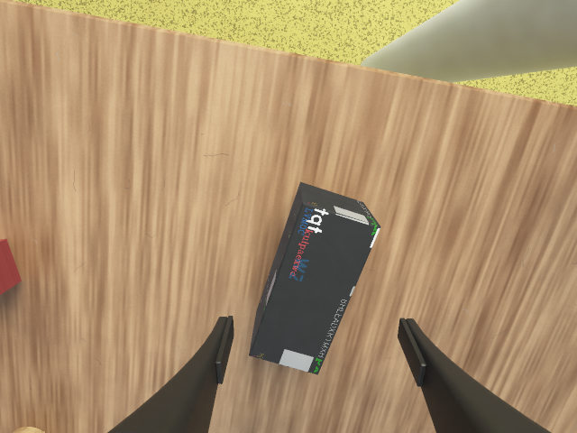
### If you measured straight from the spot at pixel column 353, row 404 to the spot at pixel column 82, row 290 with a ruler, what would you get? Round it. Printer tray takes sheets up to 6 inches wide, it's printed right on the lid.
About 8 inches

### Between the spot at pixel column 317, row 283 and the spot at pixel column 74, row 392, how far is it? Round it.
About 8 inches

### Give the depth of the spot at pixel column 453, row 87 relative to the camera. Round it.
About 7 inches

